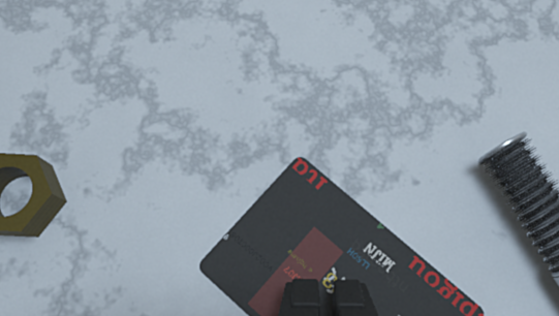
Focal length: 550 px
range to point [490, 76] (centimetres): 21.1
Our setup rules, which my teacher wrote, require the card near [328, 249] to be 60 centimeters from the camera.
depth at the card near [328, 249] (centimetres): 19.2
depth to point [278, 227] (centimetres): 19.5
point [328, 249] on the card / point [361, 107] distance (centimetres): 5.5
